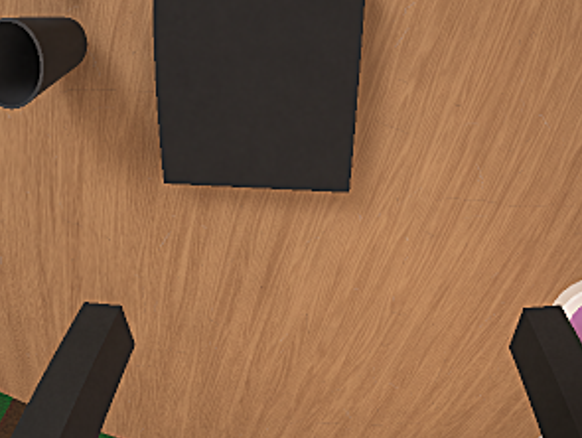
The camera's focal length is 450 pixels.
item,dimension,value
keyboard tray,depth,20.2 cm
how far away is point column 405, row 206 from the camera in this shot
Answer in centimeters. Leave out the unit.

42.6

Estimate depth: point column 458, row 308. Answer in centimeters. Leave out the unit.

48.8

